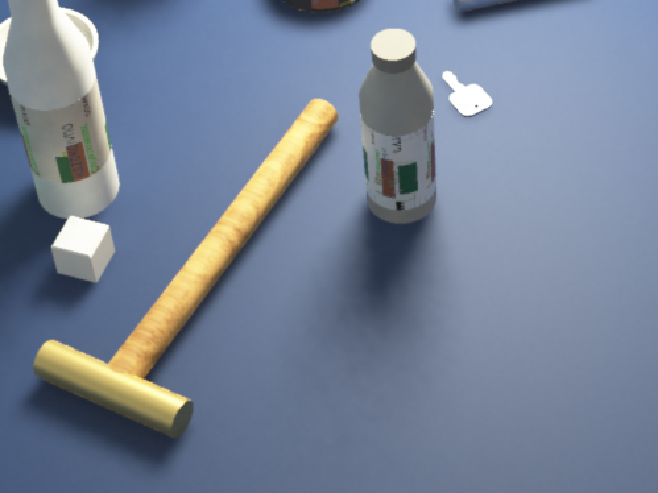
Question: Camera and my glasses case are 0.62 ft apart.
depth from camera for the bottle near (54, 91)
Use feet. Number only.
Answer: 4.3

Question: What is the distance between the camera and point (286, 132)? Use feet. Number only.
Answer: 4.7

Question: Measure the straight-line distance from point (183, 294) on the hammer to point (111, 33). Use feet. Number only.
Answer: 1

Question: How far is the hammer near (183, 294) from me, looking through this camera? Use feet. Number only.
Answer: 4.3

